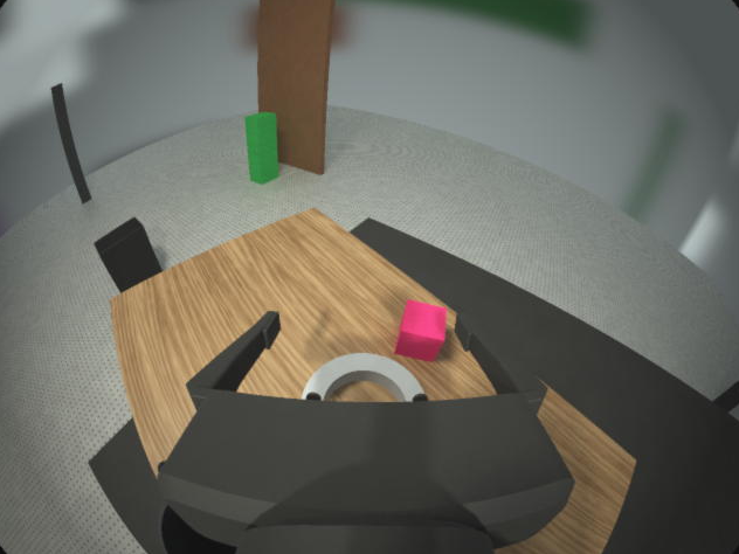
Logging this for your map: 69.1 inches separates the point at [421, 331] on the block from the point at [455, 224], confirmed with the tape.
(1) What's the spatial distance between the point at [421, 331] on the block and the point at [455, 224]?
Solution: 69.1 inches.
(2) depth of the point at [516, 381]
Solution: 3.8 inches.
